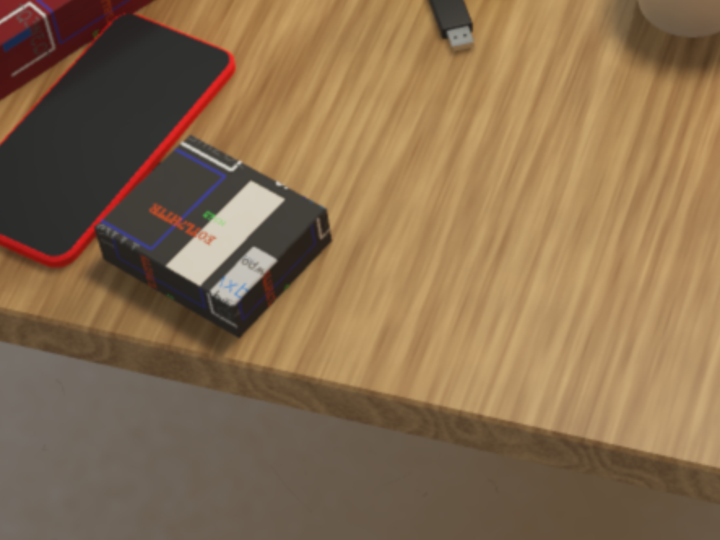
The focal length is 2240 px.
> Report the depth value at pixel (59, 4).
1193mm.
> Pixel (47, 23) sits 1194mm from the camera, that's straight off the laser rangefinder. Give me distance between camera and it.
1194mm.
